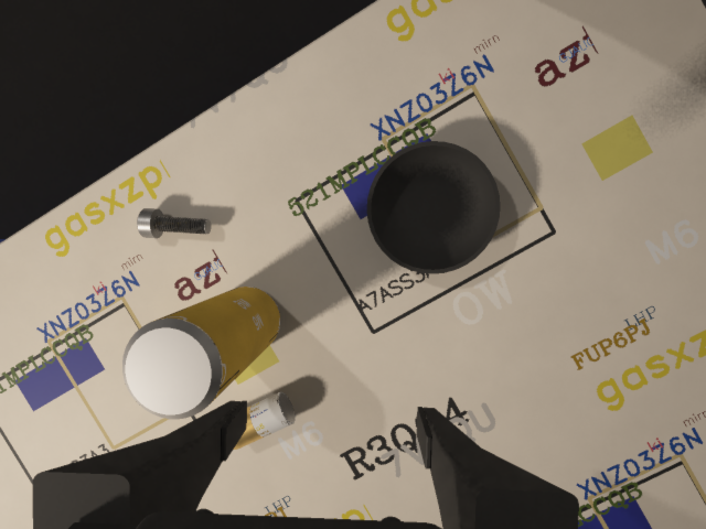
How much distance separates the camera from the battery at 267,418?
34.2 cm.

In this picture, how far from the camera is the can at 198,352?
22.8 cm.

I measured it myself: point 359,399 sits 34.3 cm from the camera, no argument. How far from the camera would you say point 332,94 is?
32.6 cm.

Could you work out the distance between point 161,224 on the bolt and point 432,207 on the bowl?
19.4 cm.

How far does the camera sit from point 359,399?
34.3 cm.

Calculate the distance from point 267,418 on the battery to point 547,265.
22.6 cm.

